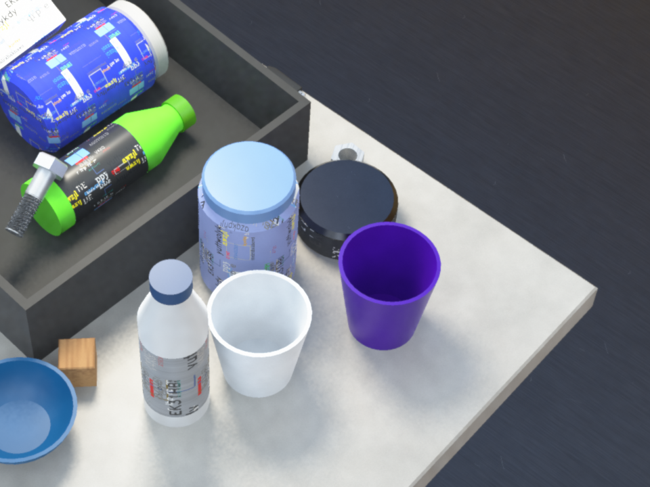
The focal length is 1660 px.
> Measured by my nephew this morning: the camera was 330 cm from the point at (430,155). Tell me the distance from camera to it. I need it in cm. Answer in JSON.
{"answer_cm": 330}
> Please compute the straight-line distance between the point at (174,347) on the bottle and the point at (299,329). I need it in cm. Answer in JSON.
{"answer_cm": 15.6}
